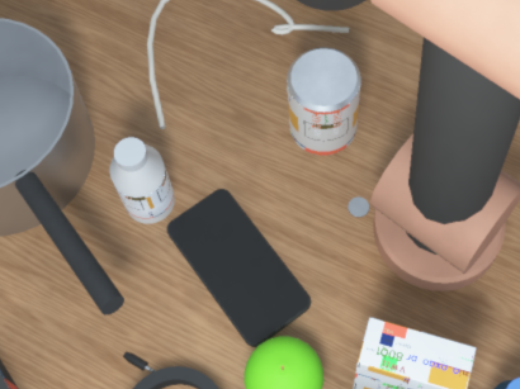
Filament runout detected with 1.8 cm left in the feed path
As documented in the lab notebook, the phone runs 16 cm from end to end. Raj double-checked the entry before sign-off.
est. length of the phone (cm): 16
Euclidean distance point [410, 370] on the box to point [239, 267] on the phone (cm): 25.9
